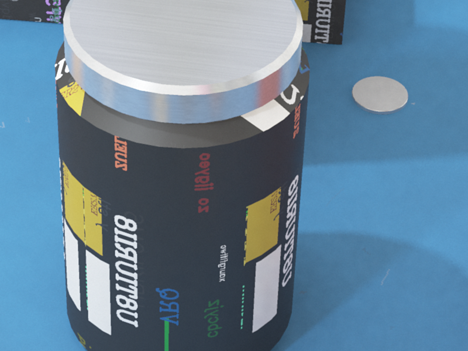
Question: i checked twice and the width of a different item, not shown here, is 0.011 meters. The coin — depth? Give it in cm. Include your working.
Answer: True size ≈ 2.4 cm
Edge pixels: (351, 95), (408, 95)
Size in pixels = 408 − 351 = 57 px
Focal length ≈ 1630 px
Distance from the camera = focal length × true size ÷ size in pixels = 1630 × 2.4 ÷ 57 = 68.6 cm
